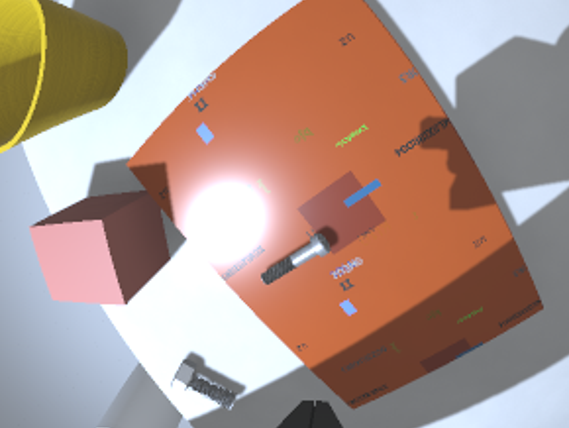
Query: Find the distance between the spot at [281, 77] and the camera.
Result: 0.174 meters
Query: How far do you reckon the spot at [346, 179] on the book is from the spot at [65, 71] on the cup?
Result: 0.155 meters
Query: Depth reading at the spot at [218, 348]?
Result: 0.251 meters
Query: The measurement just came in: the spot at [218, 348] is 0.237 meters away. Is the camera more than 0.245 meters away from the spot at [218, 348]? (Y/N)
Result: N
